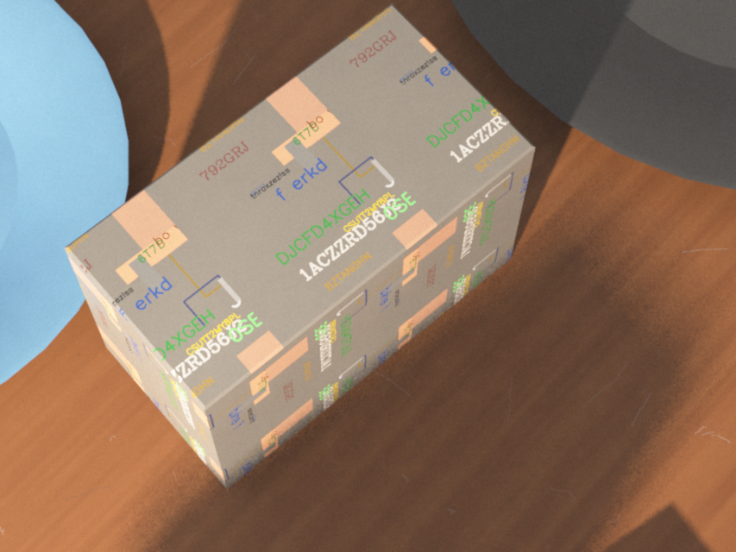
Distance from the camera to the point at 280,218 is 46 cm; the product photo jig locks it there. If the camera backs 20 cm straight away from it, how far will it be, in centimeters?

66 cm

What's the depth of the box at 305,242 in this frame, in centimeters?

45.7 cm

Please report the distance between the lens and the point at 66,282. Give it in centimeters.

52.5 cm

